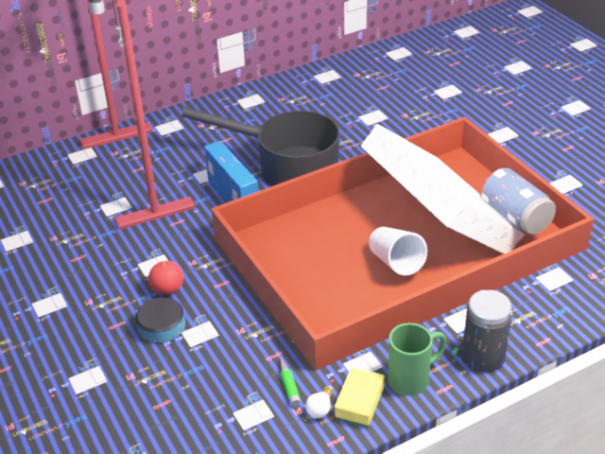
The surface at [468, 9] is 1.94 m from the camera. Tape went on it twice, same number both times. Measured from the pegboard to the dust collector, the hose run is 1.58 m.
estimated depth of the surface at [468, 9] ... 1.94 m
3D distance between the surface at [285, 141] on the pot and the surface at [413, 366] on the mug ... 0.55 m
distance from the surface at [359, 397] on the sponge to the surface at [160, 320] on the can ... 0.29 m
